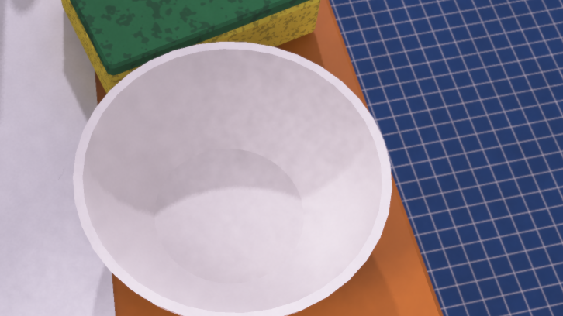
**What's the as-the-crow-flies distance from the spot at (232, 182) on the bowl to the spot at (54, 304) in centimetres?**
around 7.4 cm

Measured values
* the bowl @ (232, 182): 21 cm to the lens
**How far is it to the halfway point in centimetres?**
10.5 cm

